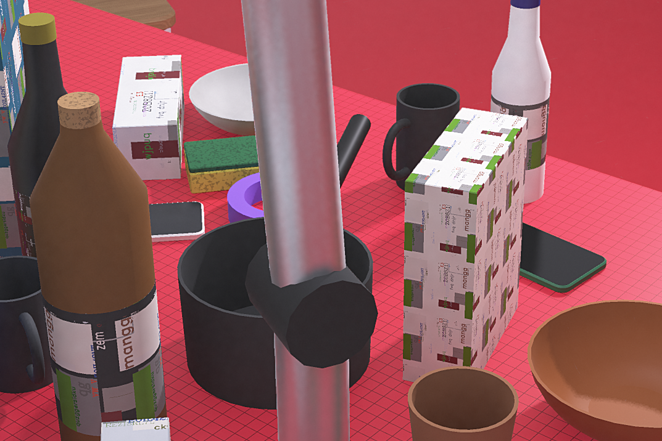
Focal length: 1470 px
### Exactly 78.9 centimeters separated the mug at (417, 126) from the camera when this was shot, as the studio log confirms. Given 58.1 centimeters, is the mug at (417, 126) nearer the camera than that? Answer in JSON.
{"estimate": false}

